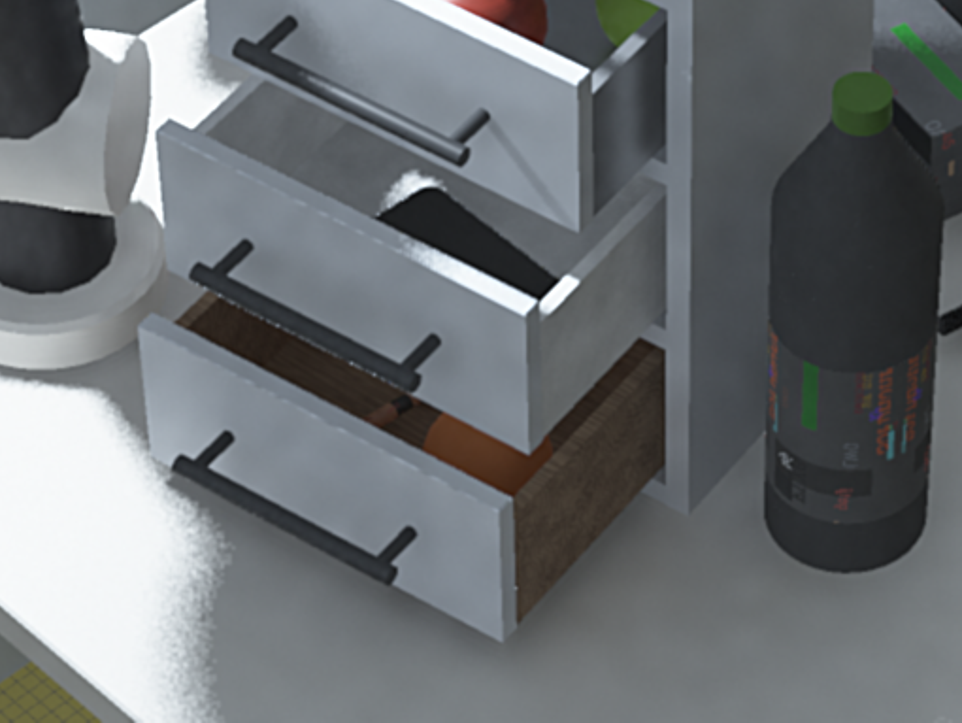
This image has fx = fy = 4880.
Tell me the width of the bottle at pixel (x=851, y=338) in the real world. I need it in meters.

About 0.09 m across.

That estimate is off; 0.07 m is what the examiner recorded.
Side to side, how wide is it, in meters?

It's 0.07 m, as stated.

